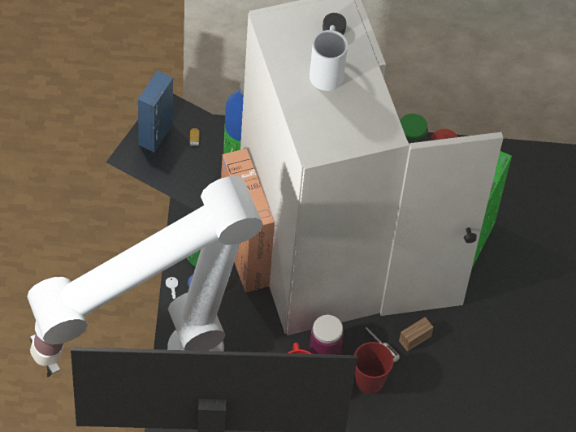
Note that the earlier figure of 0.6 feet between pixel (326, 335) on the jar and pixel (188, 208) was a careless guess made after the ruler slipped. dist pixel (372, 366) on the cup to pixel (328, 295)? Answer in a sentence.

From pixel (372, 366) on the cup to pixel (328, 295) it is 0.6 feet.

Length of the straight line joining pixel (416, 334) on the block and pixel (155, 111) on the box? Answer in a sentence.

The Euclidean distance from pixel (416, 334) on the block to pixel (155, 111) on the box measures 2.5 feet.

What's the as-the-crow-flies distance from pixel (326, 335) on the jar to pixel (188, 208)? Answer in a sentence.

Measured in 3D, the distance from pixel (326, 335) on the jar to pixel (188, 208) is 1.6 feet.

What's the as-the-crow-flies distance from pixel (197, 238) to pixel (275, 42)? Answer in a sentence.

Measured in 3D, the distance from pixel (197, 238) to pixel (275, 42) is 1.4 feet.

